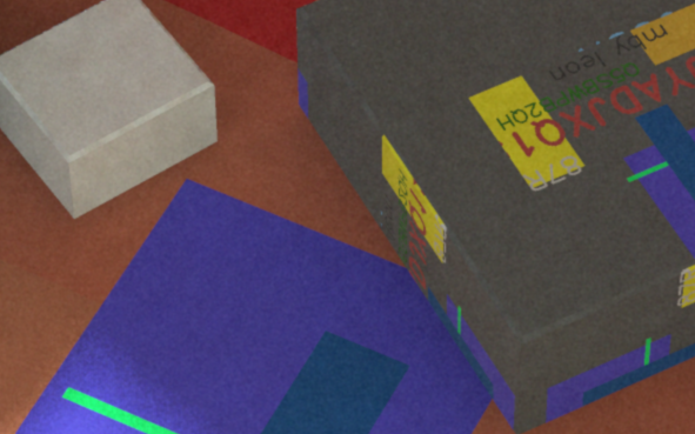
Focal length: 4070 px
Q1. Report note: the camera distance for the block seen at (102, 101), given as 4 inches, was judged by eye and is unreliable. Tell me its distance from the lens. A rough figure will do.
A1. It's roughly 26 inches from the lens.

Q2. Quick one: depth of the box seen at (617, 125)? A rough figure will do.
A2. It's roughly 25 inches from the lens.

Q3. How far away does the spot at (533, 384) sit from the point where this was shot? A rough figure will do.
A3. Looks like 25 inches.

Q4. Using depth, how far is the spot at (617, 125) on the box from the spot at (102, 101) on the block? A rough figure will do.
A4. 3 inches

